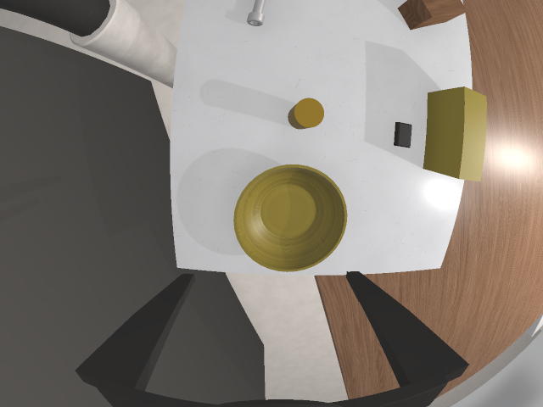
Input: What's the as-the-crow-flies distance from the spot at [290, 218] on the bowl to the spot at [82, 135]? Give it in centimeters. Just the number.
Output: 44.6
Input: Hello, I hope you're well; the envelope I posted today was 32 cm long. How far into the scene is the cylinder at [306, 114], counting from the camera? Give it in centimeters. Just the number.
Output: 19.8
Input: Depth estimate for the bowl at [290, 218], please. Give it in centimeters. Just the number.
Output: 27.8
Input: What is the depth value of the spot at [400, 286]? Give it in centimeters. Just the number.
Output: 32.4
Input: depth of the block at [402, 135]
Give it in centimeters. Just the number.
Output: 24.8
